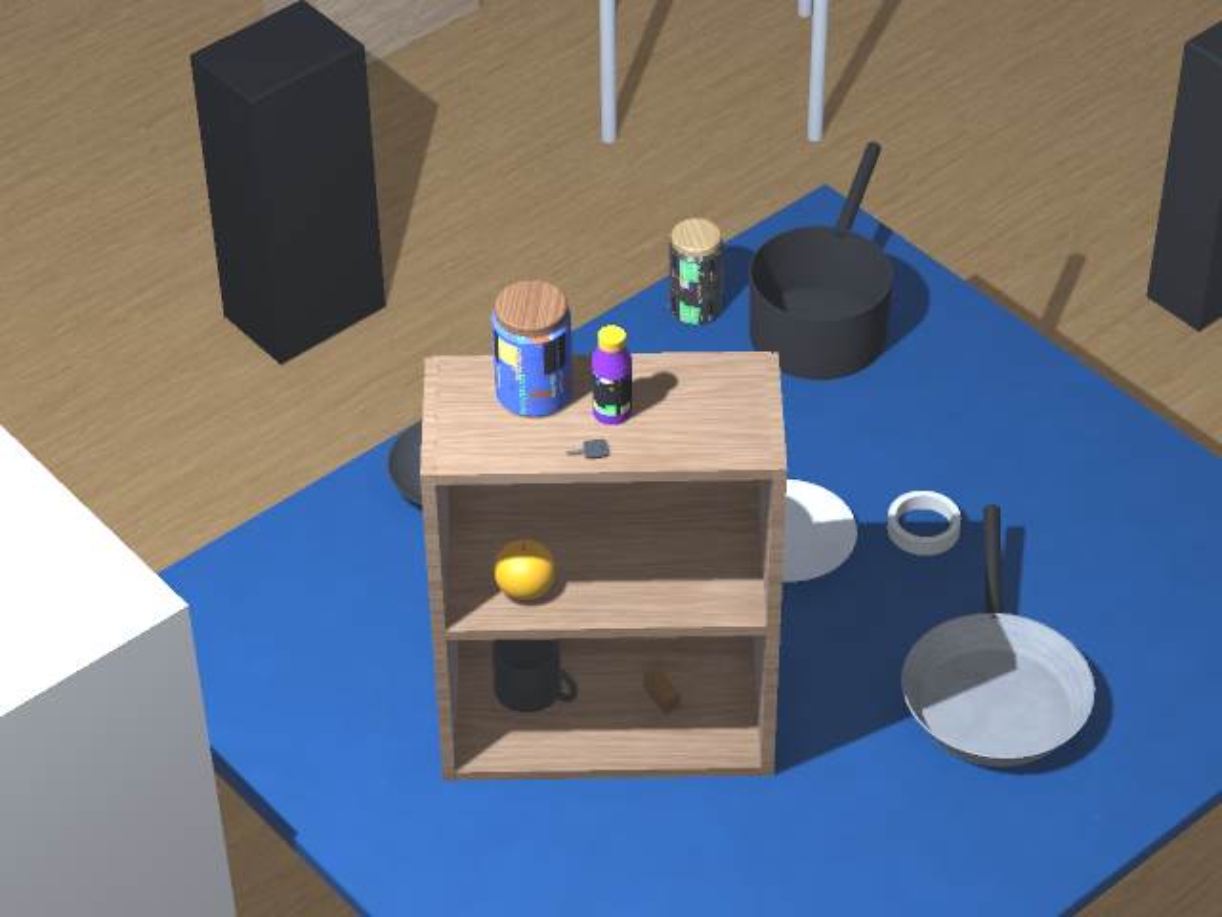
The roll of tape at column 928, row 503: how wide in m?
0.1 metres

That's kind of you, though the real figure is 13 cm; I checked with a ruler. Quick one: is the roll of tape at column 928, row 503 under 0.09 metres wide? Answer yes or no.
no

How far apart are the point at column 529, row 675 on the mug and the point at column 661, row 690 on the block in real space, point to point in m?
0.22 metres

